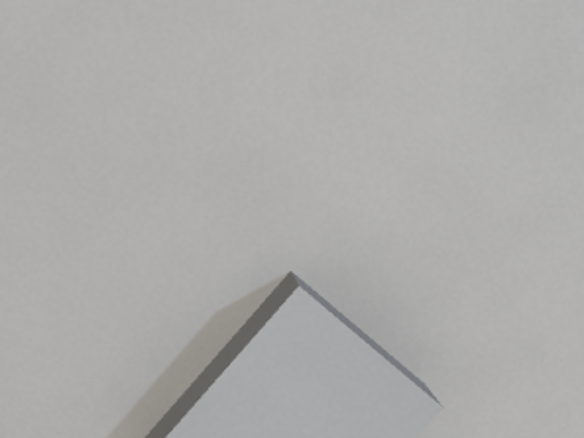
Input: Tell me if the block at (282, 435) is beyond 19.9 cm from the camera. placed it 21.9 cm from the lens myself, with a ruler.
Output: Yep
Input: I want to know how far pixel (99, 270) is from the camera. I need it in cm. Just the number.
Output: 23
